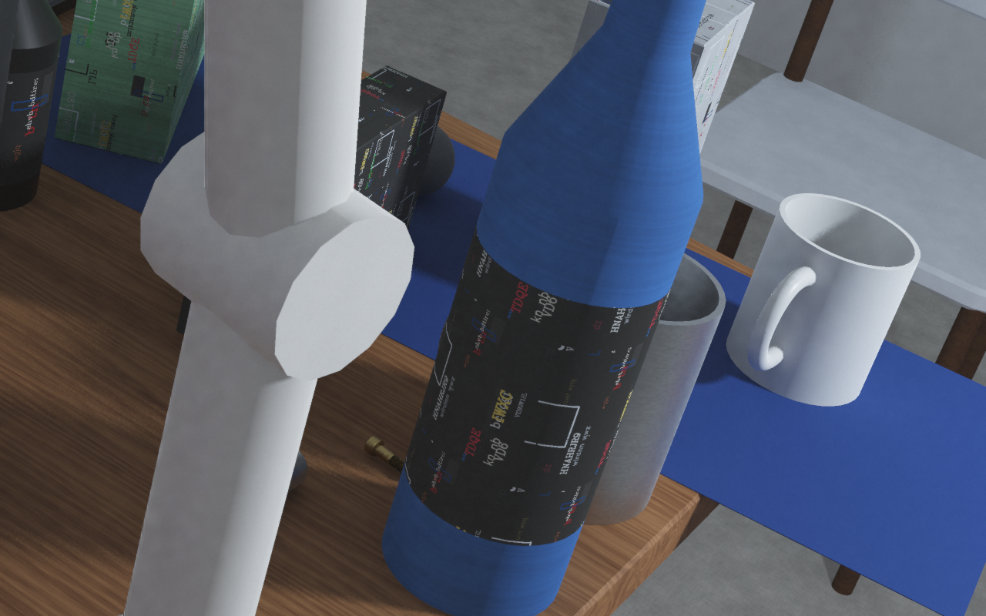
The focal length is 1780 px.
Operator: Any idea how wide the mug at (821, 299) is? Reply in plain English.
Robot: Roughly 0.074 m.
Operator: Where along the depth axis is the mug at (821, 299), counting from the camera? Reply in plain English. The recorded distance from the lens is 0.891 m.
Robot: 0.891 m.
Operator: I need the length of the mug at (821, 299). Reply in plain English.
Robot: 0.112 m.
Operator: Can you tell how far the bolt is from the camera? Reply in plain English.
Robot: 0.773 m.
